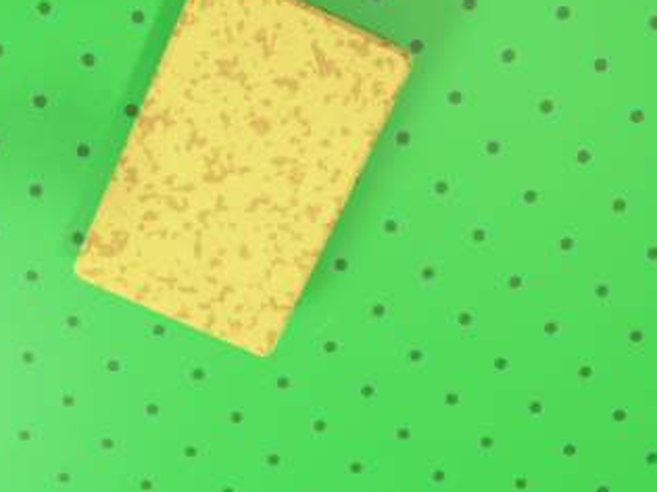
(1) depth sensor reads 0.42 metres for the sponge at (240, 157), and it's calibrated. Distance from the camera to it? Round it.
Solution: 0.42 metres.
